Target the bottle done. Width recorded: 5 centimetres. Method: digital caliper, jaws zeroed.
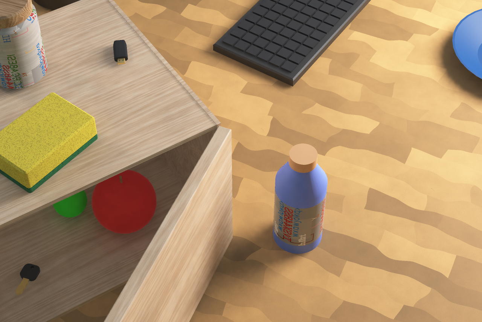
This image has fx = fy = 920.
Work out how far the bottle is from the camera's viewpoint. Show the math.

Actual span ≈ 5.0 cm (as stated)
Edges: (274, 197), (325, 200)
Span in pixels = √((325 - 274)² + (200 - 197)²) = 51 px
Distance from the camera = focal length · actual span / span in pixels = 920 · 5.0 / 51 = 90.2 cm
